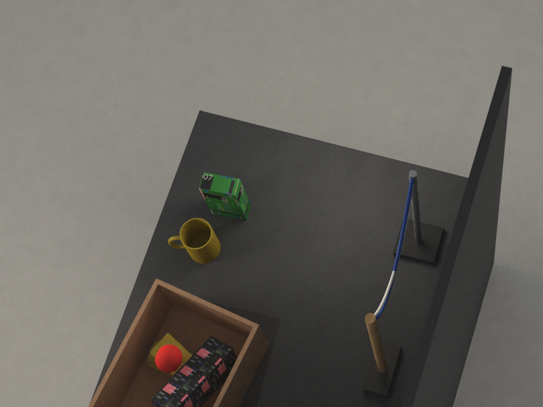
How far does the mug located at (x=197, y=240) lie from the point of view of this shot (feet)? 9.7ft
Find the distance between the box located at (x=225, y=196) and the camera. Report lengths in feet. 9.3ft
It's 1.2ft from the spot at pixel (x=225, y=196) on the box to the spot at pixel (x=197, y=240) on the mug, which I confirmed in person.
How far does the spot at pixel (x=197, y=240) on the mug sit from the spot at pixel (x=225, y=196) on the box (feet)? 1.2ft
